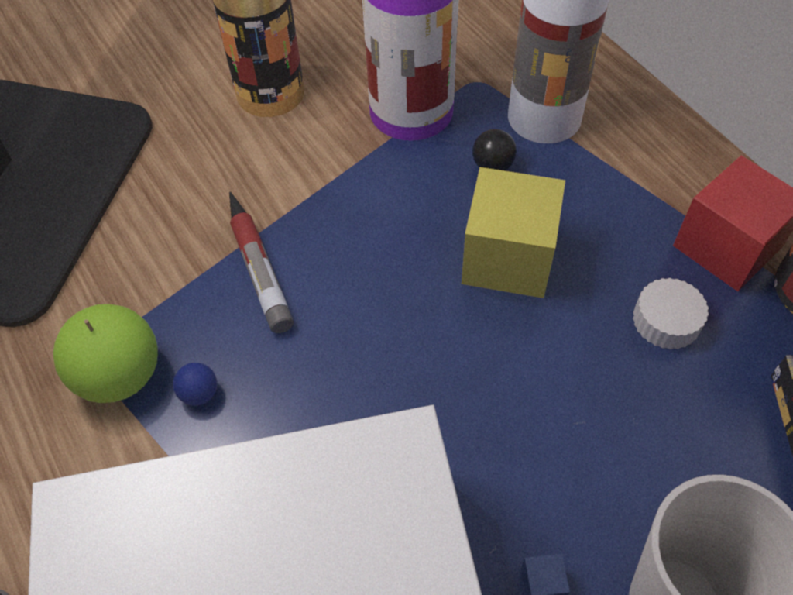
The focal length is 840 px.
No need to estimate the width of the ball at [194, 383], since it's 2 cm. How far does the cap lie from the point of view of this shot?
about 41.4 cm
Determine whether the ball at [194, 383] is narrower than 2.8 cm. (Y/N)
Y
